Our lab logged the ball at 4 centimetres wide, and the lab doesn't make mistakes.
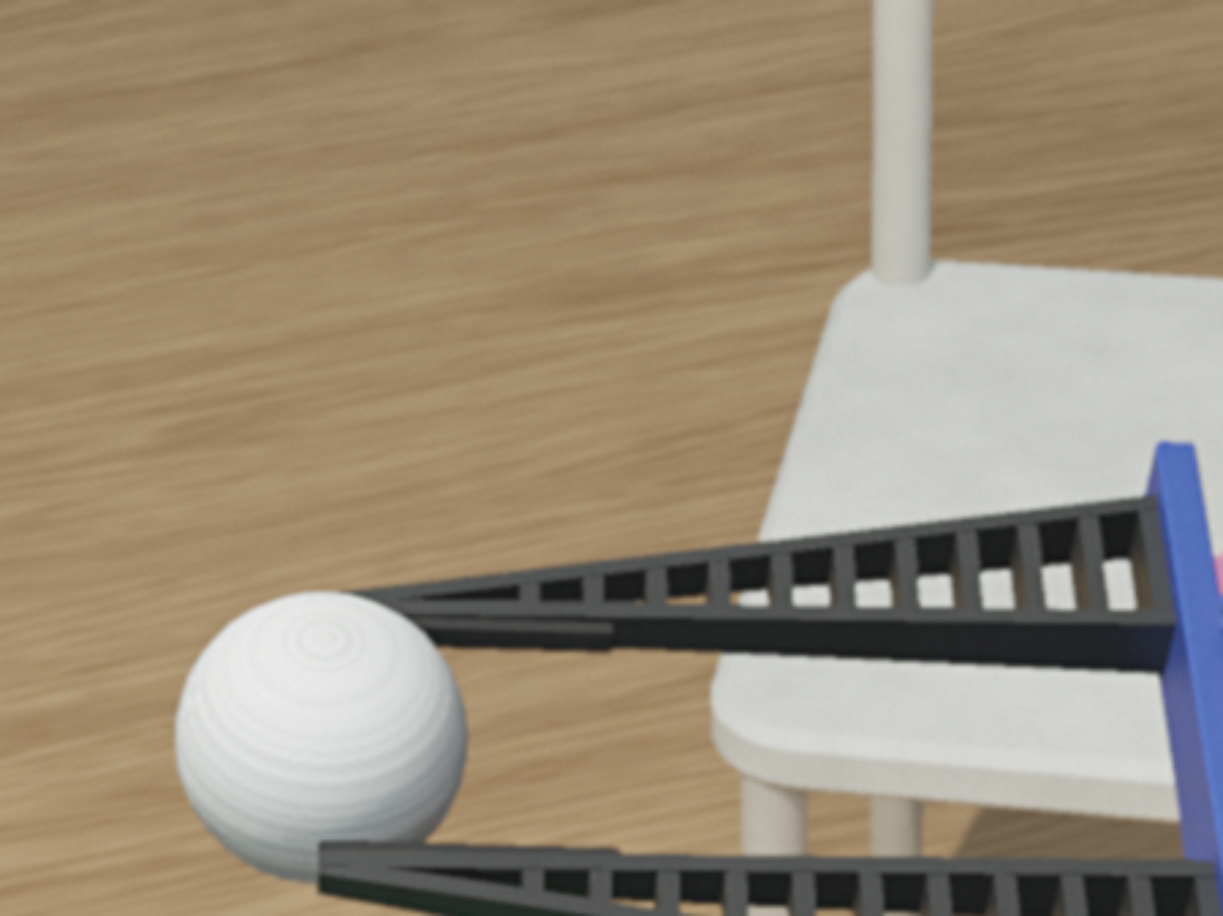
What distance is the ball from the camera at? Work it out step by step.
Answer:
Actual span ≈ 4.0 cm (as stated)
Endpoints: (185, 787), (452, 680)
Span in pixels = √((452 - 185)² + (787 - 680)²) = 288 px
Focal length ≈ 4070 px
Distance from the camera = focal length · actual span / span in pixels = 4070 · 4.0 / 288 = 56.5 cm
